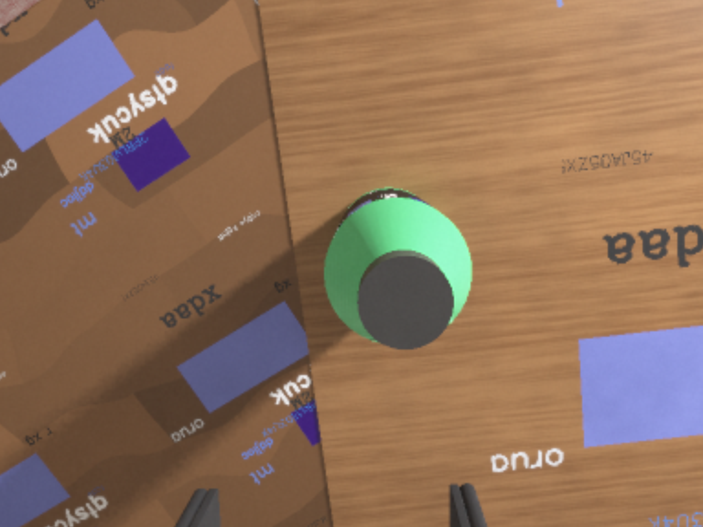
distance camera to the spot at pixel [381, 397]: 35.1 cm.
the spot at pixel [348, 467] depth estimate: 36 cm.
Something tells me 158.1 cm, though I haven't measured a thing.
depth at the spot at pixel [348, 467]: 36 cm.
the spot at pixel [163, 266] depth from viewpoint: 34.3 cm.
